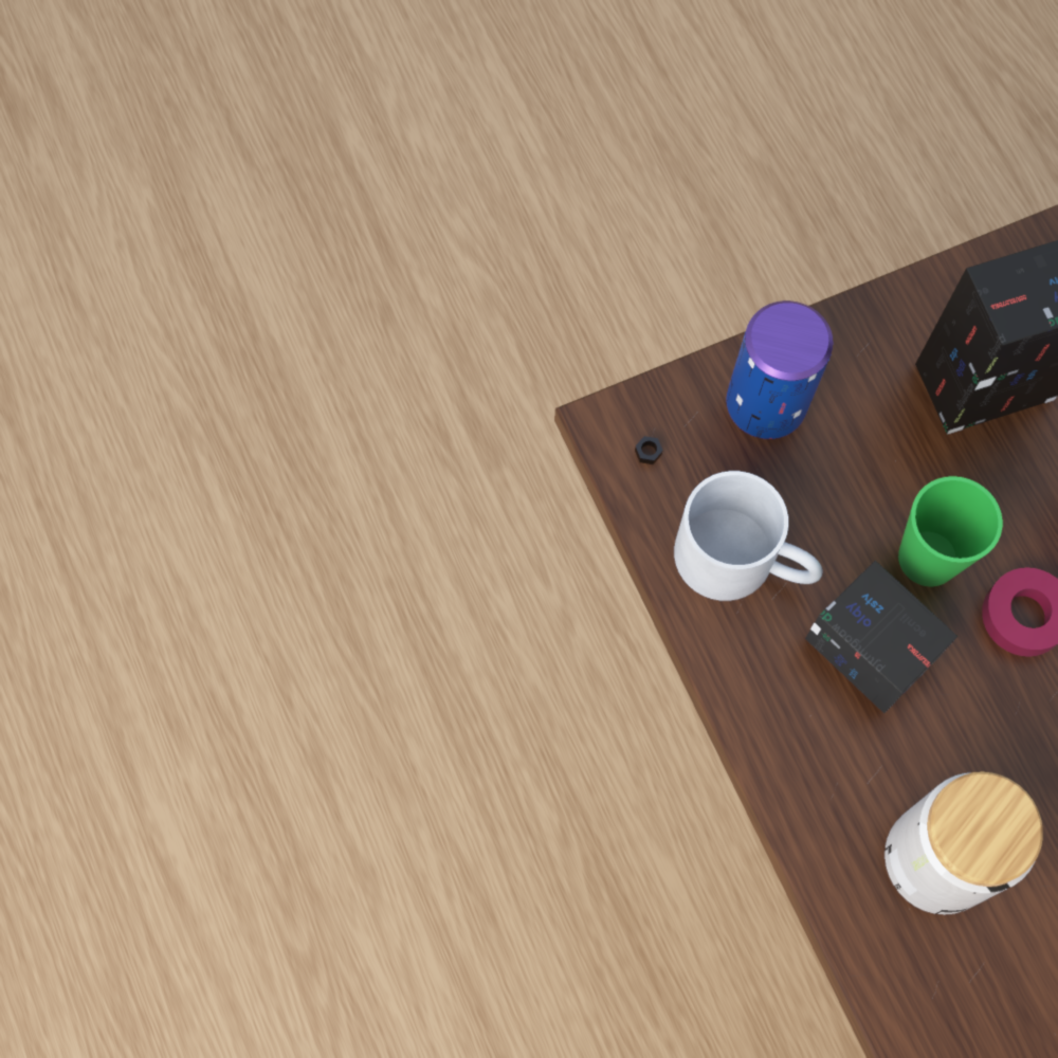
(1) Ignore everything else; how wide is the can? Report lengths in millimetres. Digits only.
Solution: 64
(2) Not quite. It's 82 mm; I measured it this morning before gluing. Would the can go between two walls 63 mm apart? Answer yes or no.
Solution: No
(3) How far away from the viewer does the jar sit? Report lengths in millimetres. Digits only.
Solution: 1501
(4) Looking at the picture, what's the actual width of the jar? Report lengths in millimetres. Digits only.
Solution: 103
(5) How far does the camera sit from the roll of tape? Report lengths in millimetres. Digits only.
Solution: 1730
